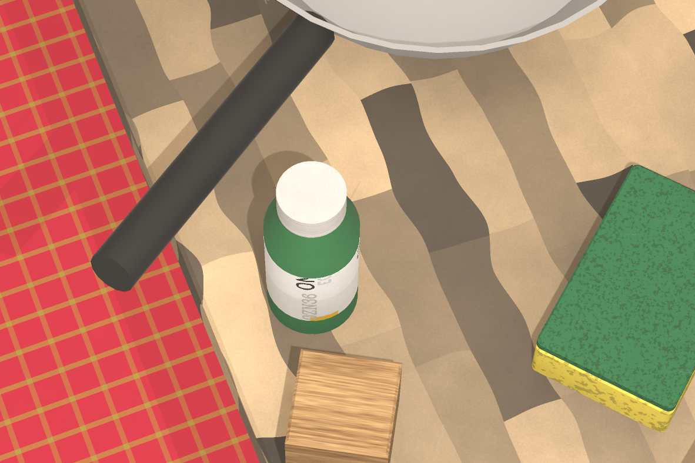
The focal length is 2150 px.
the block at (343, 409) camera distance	925 mm.
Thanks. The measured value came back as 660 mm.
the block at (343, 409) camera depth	660 mm.
